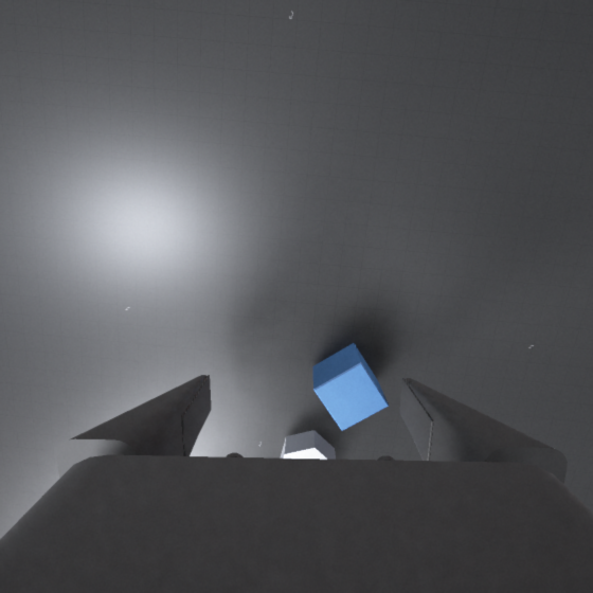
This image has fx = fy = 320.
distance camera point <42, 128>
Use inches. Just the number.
5.3
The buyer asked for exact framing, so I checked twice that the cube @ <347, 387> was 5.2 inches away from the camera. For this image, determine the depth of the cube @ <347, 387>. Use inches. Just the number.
5.2
